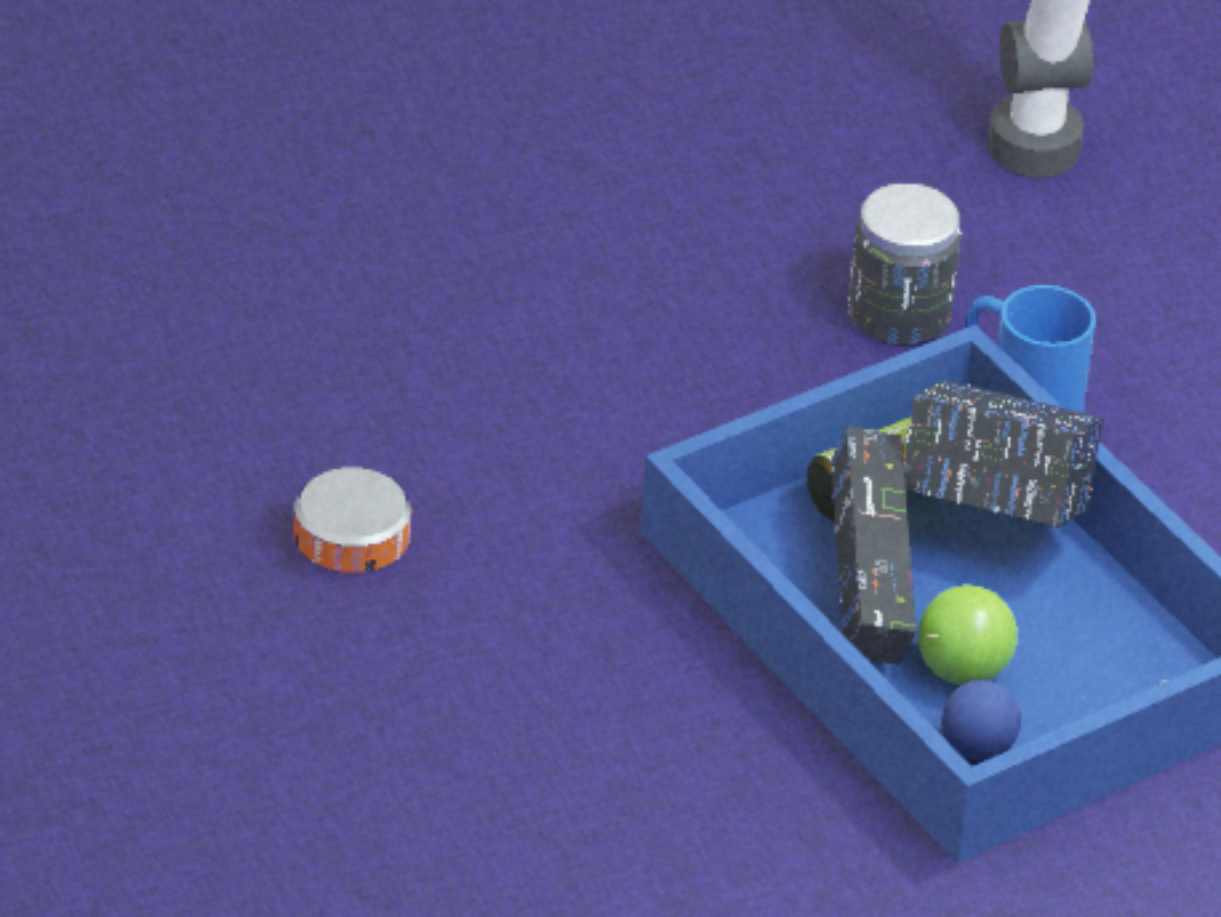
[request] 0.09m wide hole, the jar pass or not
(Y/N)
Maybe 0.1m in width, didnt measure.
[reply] Y
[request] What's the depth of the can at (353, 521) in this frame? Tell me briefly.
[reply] That's 4.46m.
